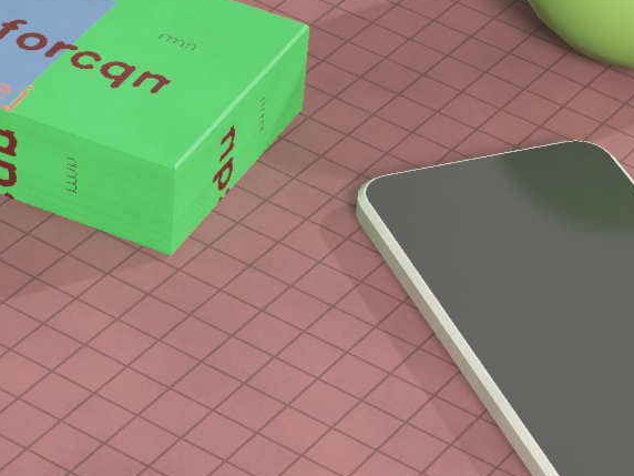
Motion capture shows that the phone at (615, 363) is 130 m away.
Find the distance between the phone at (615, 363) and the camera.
About 0.679 m, going by the photo. Is 130 m a typo?
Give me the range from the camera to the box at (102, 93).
0.717 m.
